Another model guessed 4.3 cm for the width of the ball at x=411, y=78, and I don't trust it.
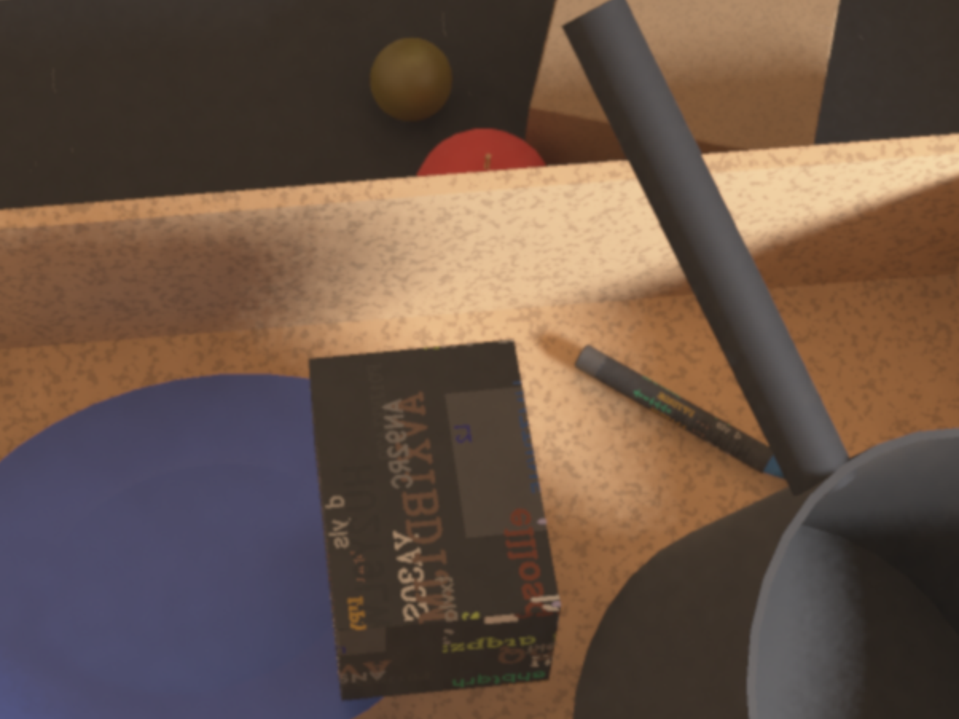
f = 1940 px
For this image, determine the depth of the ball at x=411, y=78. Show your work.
Actual size ≈ 3.9 cm
Endpoints: (370, 79), (451, 79)
Size in pixels = 451 - 370 = 81 px
Distance = focal length · actual size / size in pixels = 1940 · 3.9 / 81 = 93.4 cm
